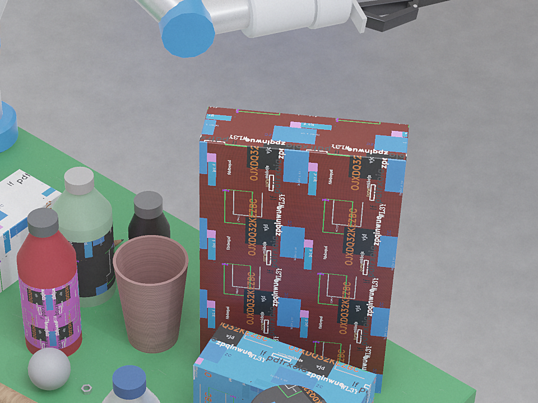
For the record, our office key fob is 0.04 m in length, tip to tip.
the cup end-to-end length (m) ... 0.12
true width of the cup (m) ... 0.07
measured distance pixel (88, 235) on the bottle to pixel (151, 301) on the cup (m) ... 0.1
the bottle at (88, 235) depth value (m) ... 1.54
